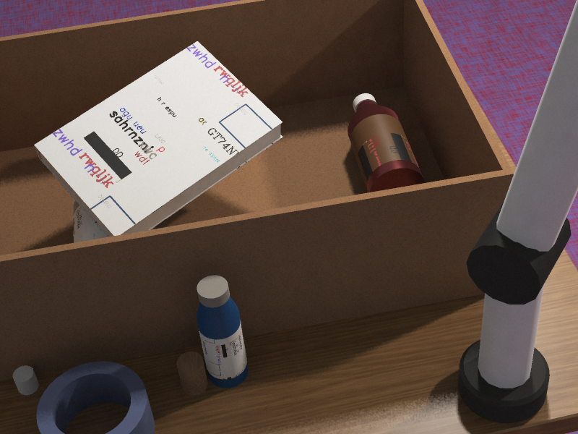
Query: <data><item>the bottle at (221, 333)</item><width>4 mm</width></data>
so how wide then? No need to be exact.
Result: 4 mm can't be right. It looks like about 4 cm.
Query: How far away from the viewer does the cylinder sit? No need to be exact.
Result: Looks like 98 cm.
